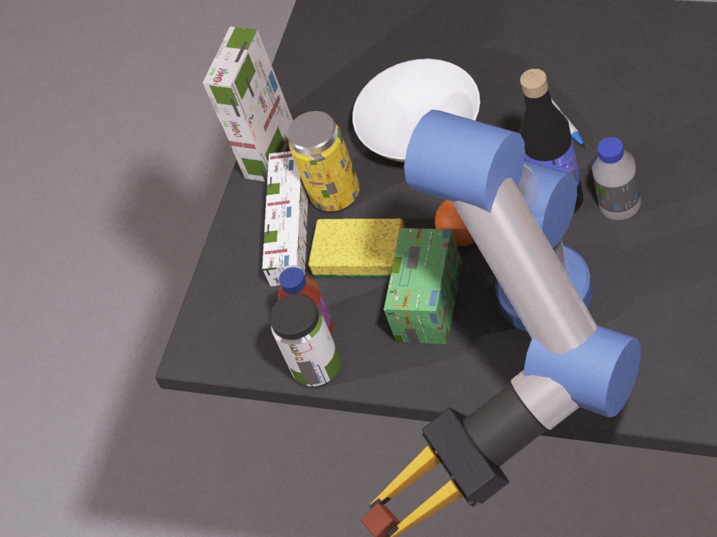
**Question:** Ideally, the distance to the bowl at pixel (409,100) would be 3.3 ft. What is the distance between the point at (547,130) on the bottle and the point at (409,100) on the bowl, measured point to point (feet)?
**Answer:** 1.1

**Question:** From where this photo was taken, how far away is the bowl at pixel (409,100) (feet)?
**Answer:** 7.9

